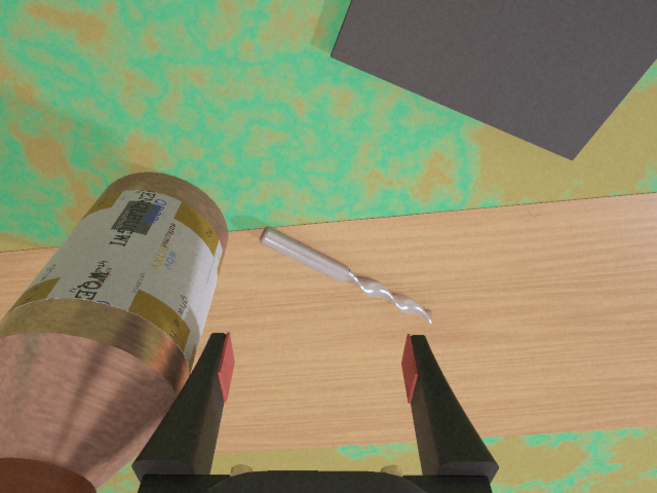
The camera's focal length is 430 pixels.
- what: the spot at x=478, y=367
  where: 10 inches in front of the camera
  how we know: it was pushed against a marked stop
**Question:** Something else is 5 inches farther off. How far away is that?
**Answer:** 15 inches

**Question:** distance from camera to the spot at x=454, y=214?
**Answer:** Approx. 7.3 inches

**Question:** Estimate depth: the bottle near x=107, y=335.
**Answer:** Approx. 4.4 inches

